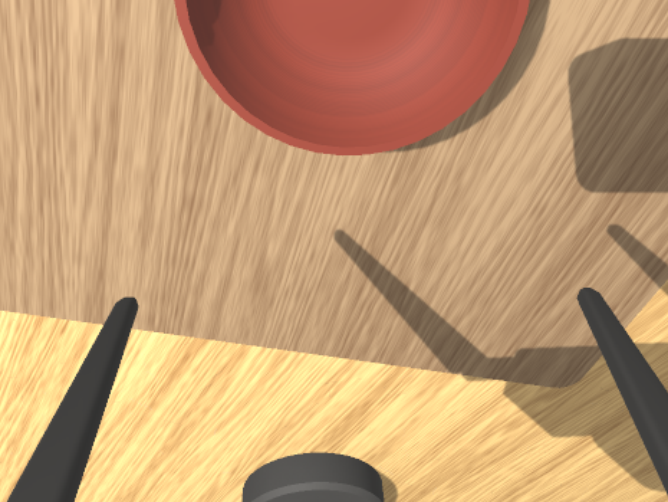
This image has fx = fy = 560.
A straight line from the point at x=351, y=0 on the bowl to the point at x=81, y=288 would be 16.6 centimeters long.
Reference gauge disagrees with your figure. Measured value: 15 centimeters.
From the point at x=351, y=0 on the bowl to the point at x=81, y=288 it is 15 centimeters.
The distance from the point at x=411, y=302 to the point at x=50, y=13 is 16.3 centimeters.
